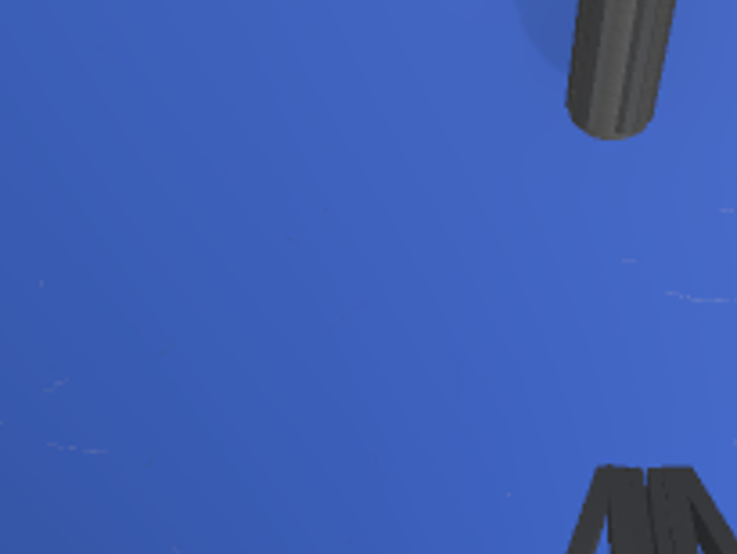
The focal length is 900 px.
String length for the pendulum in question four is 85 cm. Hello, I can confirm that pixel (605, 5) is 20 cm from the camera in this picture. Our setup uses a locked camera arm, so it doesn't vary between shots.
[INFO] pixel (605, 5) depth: 20 cm.
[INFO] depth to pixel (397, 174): 27 cm.
